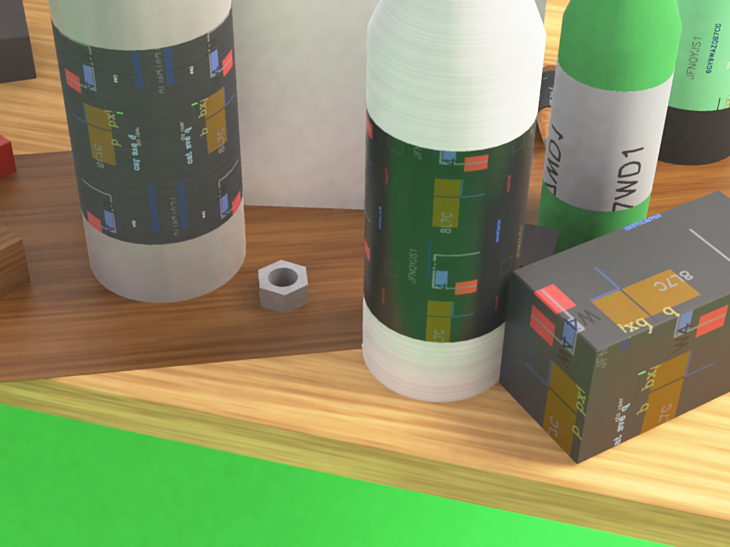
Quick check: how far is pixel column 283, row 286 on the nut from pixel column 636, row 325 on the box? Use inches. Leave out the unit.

8.3

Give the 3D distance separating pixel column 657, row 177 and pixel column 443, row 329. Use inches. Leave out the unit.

9.7

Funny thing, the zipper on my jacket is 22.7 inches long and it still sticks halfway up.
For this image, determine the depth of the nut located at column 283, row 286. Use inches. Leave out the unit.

28

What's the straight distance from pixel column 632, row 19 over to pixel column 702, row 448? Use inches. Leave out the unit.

8.3

